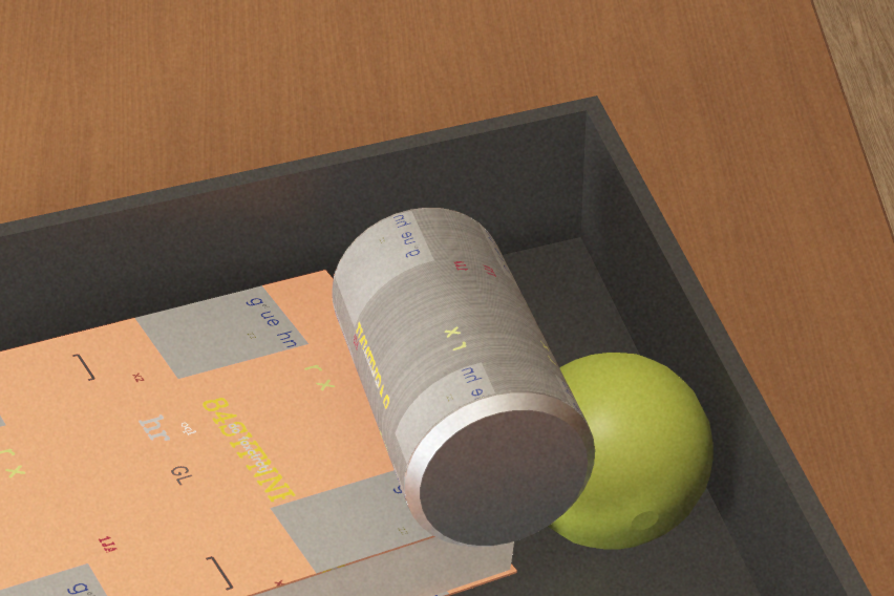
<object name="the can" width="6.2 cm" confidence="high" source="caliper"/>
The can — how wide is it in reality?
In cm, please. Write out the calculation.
Physical size: about 6.2 cm (given)
No estimate is needed, so the answer is 6.2 cm.
